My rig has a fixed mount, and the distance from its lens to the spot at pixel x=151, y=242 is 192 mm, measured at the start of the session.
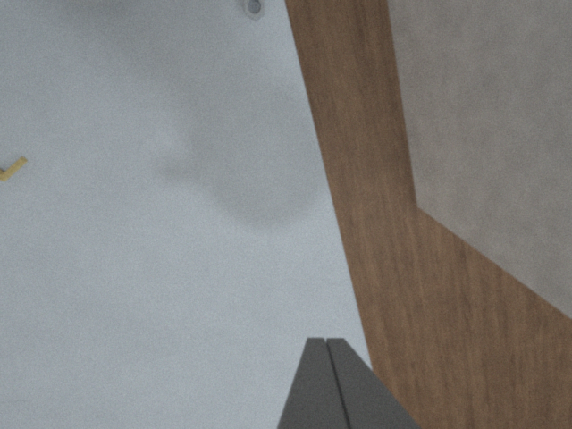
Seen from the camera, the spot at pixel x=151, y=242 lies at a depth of 192 mm.
